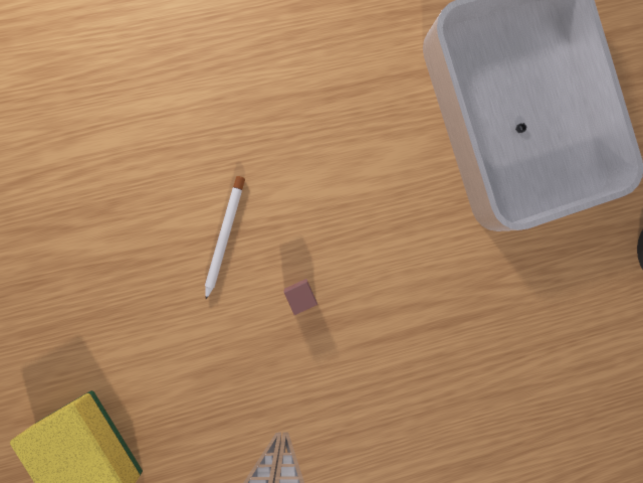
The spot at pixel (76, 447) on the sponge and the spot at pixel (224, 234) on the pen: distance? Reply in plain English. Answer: The direct distance between the spot at pixel (76, 447) on the sponge and the spot at pixel (224, 234) on the pen works out to 24.5 cm.
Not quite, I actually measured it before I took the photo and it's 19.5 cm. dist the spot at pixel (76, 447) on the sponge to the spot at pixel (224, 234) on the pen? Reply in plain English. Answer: Taking depth into account, the spot at pixel (76, 447) on the sponge and the spot at pixel (224, 234) on the pen are 19.5 cm apart.
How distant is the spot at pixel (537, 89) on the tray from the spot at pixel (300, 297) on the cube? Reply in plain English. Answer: Taking depth into account, the spot at pixel (300, 297) on the cube and the spot at pixel (537, 89) on the tray are 28.9 cm apart.
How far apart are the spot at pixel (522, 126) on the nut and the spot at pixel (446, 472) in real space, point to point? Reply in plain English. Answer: The straight-line distance between the spot at pixel (522, 126) on the nut and the spot at pixel (446, 472) is 32.4 cm.
